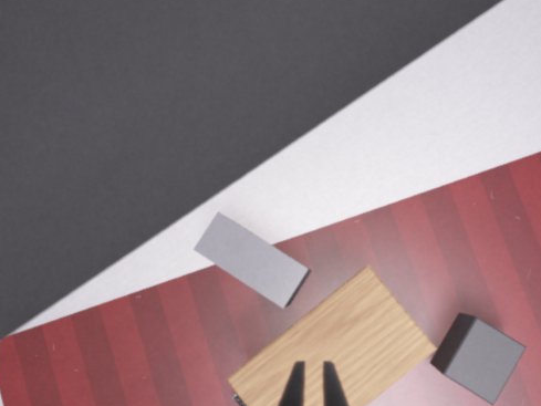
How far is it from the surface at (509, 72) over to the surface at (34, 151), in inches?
approx. 42.9 inches
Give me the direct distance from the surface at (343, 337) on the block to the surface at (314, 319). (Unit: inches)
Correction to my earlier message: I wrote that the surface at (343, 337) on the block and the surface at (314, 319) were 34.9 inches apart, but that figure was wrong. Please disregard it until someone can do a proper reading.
approx. 0.8 inches
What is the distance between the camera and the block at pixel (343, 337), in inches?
approx. 9.8 inches
